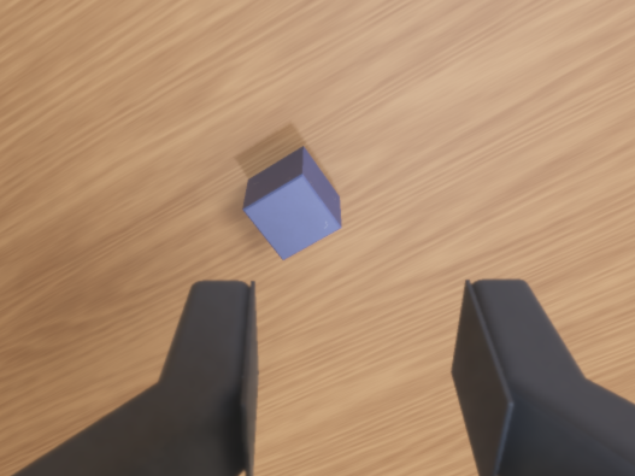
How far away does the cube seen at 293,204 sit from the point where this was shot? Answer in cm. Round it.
23 centimeters.

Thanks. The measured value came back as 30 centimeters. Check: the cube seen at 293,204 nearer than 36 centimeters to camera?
Yep.

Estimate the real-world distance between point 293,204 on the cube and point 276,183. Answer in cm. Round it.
1 centimeter.

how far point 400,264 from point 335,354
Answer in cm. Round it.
6 centimeters.

